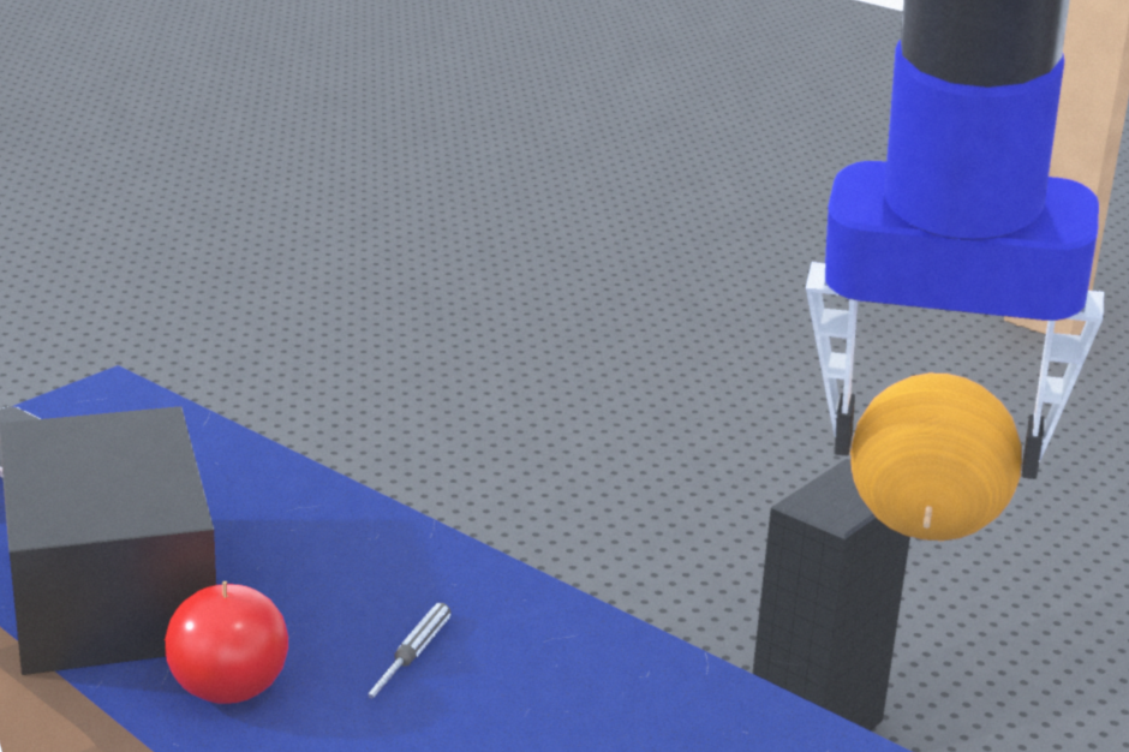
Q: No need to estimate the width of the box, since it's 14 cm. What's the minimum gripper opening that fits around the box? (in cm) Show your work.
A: True size = 14.0 cm, as given
Answer: 14.0 cm
